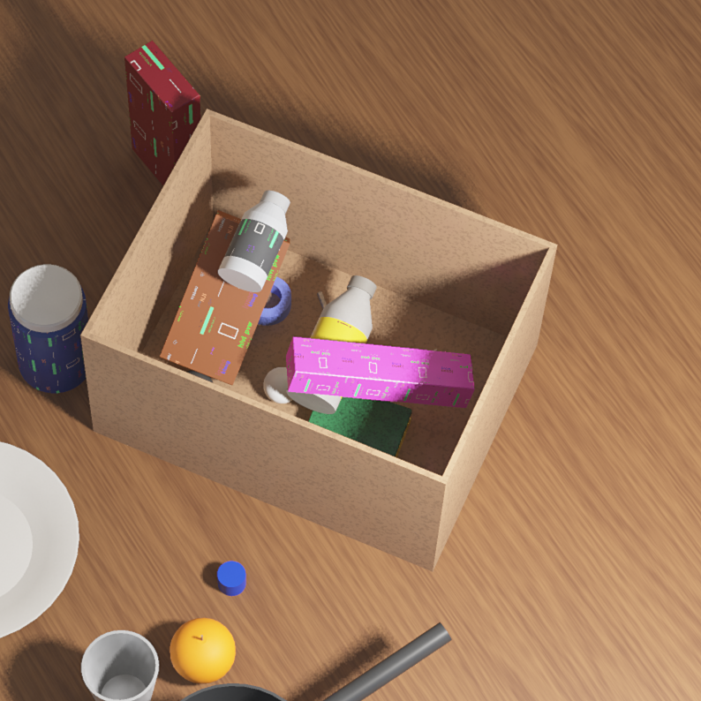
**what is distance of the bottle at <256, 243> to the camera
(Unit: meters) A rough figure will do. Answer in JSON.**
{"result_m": 2.7}

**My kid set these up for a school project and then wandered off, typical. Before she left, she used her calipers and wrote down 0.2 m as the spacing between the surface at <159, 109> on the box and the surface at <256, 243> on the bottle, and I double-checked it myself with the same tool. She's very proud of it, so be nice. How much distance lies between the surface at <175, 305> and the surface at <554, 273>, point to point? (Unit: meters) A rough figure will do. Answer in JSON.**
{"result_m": 0.4}

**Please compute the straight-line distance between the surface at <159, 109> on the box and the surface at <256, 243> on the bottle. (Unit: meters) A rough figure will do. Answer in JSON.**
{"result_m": 0.2}

